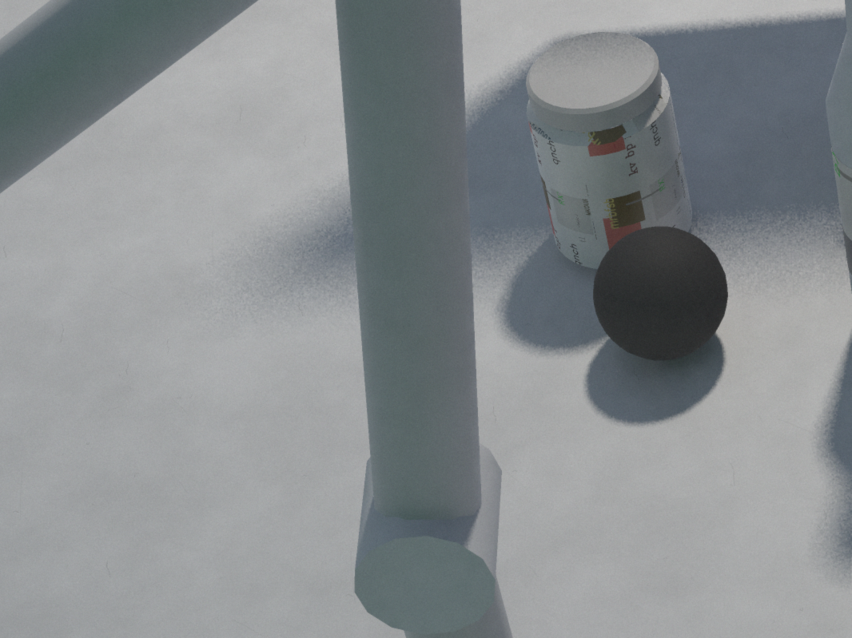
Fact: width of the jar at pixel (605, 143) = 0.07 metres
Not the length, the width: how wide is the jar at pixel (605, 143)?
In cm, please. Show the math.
Real span ≈ 7.0 cm (given)
No estimate is needed, so the answer is 7.0 cm.
